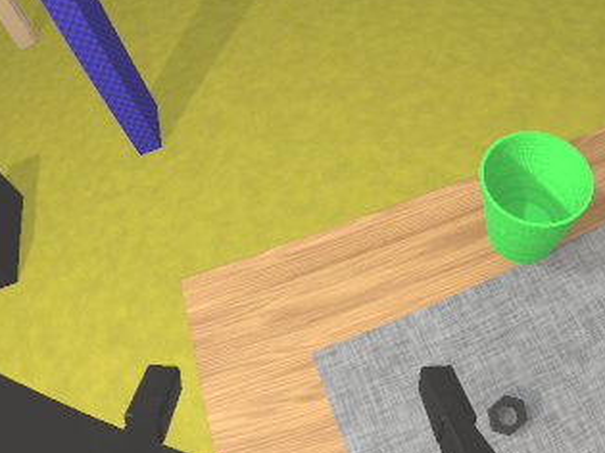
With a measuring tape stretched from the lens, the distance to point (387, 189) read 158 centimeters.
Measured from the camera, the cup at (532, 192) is 42 centimeters away.
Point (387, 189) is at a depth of 158 centimeters.
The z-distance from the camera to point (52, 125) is 212 centimeters.
